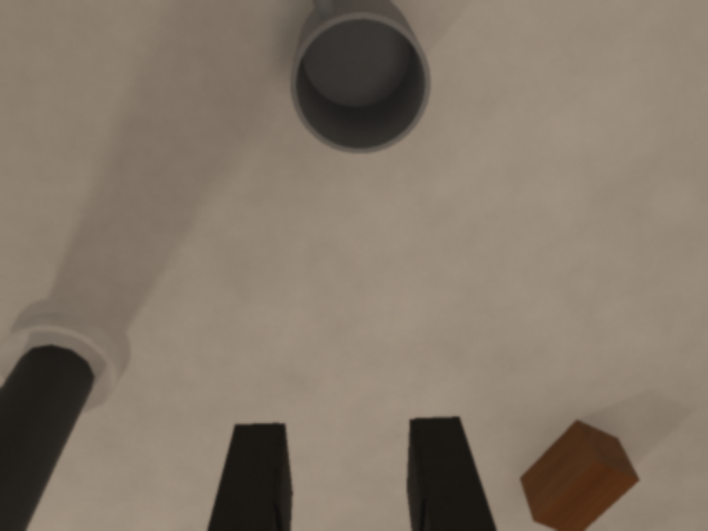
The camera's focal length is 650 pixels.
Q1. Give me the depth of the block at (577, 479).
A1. Roughly 21.4 in.

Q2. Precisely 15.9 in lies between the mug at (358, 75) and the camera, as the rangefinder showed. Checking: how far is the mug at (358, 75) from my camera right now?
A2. 15.9 in.

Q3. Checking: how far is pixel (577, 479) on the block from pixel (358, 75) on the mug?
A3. It comes to 14.4 in.

